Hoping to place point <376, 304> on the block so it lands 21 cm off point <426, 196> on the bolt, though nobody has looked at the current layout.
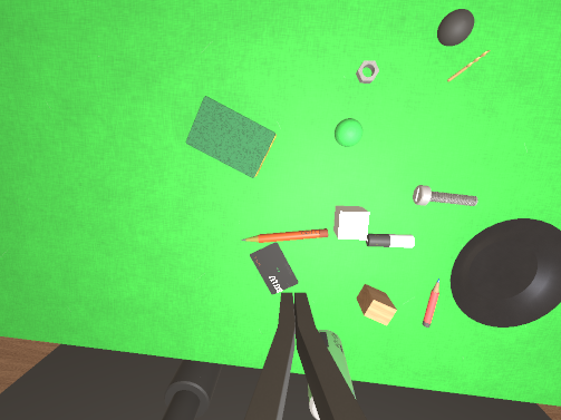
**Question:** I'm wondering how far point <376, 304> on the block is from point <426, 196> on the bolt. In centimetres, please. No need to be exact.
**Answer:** 18

